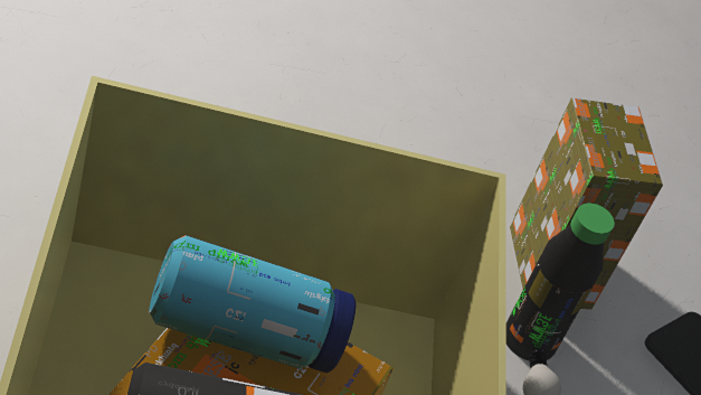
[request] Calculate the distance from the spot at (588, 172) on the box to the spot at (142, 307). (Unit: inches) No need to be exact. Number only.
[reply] 14
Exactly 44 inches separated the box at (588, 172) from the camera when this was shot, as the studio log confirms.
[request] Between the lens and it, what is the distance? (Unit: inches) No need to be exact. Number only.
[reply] 44
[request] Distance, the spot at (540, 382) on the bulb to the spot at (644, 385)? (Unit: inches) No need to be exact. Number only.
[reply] 4
